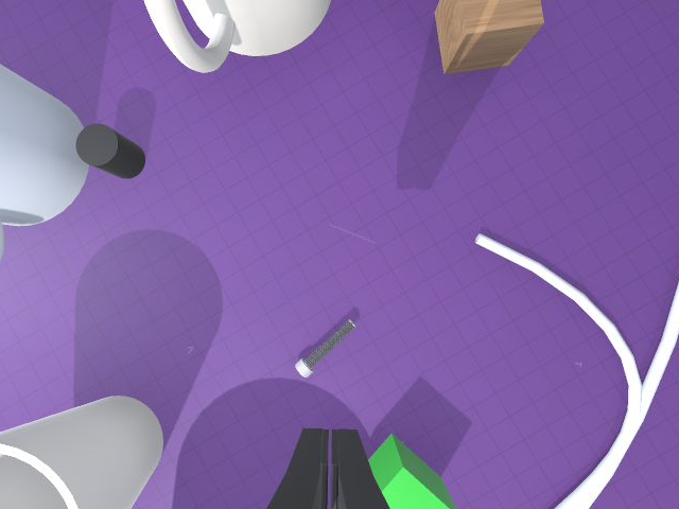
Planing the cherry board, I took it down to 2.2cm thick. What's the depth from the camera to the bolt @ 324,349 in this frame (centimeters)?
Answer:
19.7cm.
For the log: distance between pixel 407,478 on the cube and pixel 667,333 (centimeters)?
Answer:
15.6cm.
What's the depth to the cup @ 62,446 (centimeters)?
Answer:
13.4cm.
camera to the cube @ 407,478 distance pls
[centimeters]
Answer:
16.8cm.
